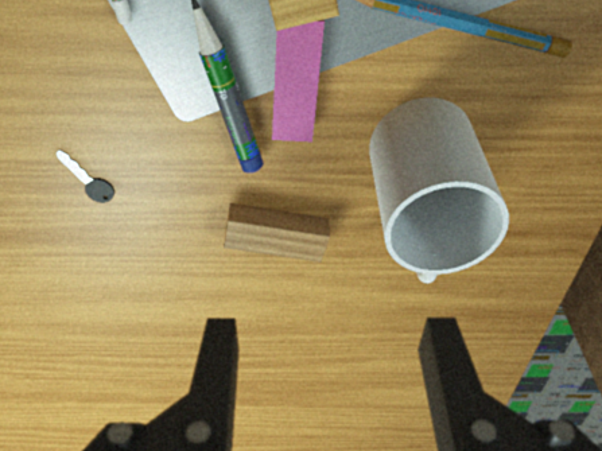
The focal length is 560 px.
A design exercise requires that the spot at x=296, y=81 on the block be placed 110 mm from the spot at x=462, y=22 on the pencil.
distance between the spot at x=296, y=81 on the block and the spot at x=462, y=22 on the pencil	103 mm.
